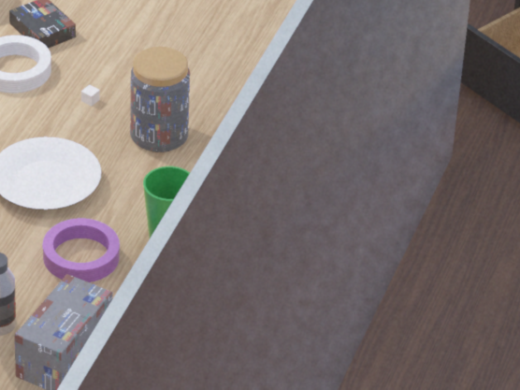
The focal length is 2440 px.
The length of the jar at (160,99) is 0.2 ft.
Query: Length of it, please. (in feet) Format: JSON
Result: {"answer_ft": 0.2}
